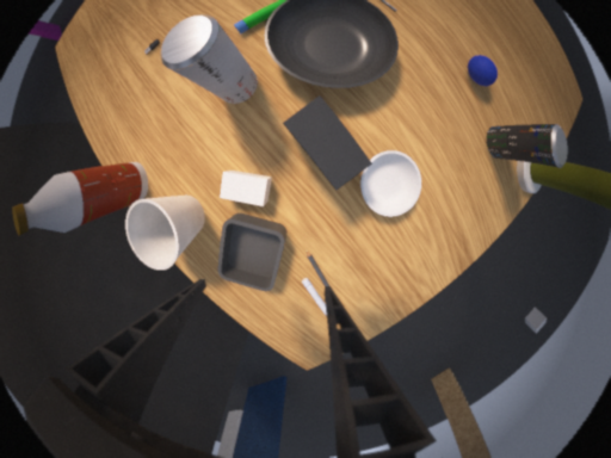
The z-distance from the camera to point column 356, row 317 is 32.6 cm.
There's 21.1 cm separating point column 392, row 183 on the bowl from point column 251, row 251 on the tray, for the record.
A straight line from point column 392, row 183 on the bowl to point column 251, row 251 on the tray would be 21.1 cm long.
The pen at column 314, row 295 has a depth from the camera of 30.1 cm.
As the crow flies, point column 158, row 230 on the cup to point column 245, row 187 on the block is 14.4 cm.
